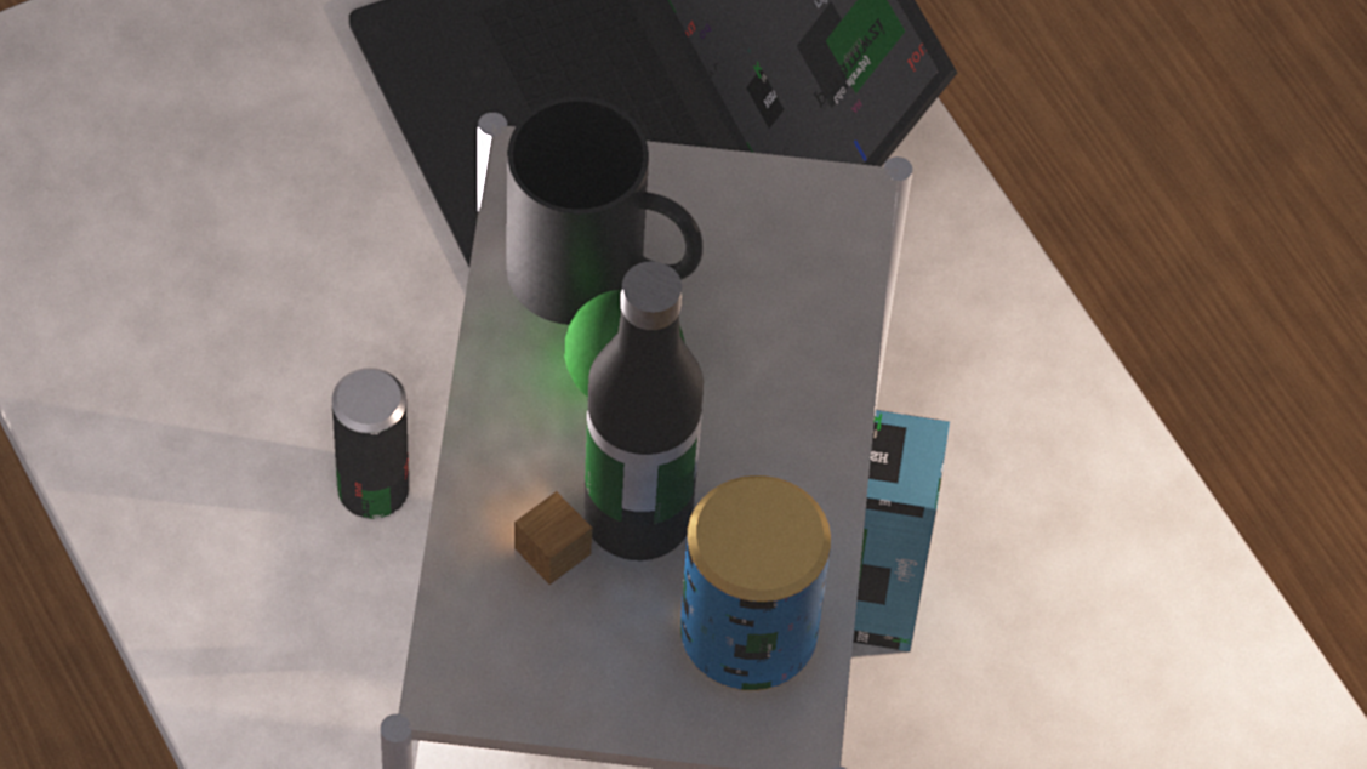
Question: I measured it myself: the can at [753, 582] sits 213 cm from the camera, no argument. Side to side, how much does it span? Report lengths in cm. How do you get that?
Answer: Depth ≈ 213.0 cm, as given
Edges: (684, 576), (824, 590)
Span in the image = √((824 − 684)² + (590 − 576)²) = 141 px
Focal length ≈ 4120 px
Real span = depth × span in the image ÷ focal length = 213.0 × 141 ÷ 4120 = 7.3 cm
